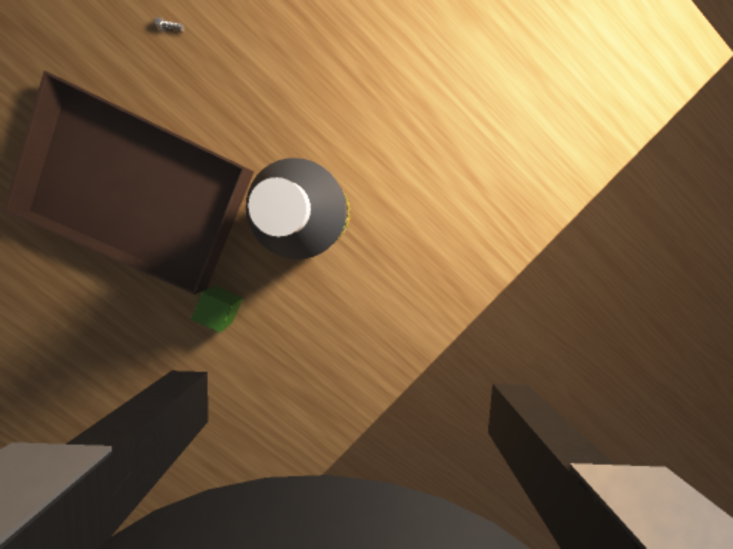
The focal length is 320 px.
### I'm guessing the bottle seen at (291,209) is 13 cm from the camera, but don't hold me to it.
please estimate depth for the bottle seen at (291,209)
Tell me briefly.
I'd estimate 16.6 cm.

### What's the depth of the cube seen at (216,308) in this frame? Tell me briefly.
Roughly 30.8 cm from the viewpoint.

